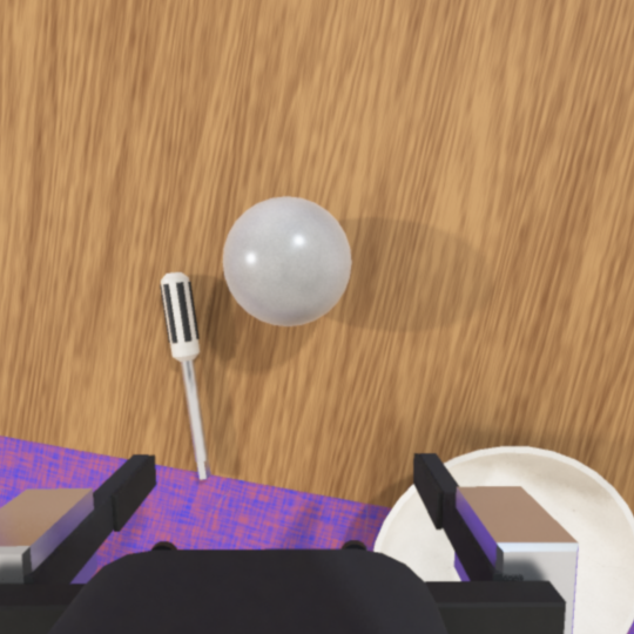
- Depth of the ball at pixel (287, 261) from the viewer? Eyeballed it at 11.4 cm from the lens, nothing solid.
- approximately 14.4 cm
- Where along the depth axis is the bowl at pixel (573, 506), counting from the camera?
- approximately 19.8 cm
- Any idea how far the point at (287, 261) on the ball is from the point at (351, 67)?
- approximately 11.7 cm
